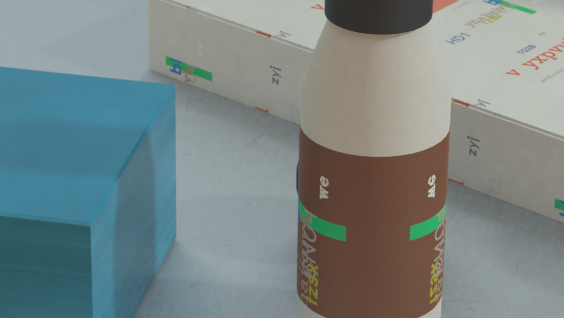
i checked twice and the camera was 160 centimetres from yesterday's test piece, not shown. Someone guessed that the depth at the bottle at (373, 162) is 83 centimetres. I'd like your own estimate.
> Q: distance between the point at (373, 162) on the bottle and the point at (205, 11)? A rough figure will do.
20 centimetres
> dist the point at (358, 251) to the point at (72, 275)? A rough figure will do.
8 centimetres
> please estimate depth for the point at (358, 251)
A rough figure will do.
69 centimetres
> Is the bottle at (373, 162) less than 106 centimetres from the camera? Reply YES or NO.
YES
